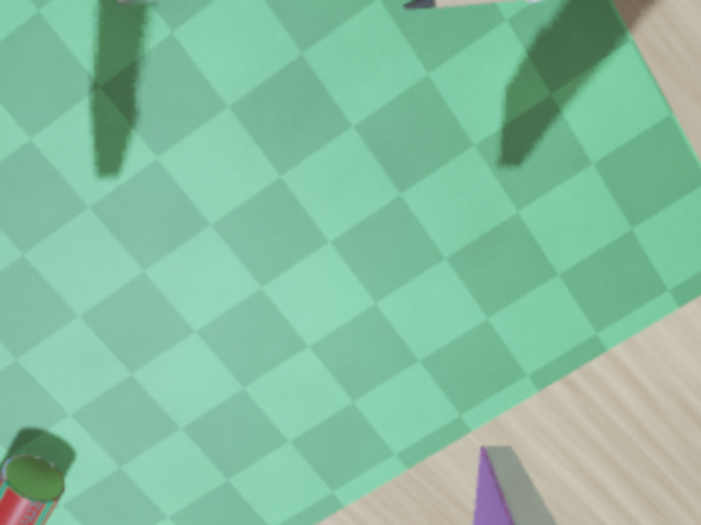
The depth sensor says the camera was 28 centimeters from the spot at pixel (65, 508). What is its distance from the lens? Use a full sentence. The range from the camera to the spot at pixel (65, 508) is 28 centimeters.
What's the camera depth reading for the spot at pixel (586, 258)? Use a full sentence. Relative to the camera, the spot at pixel (586, 258) sits at a depth of 26.4 centimeters.
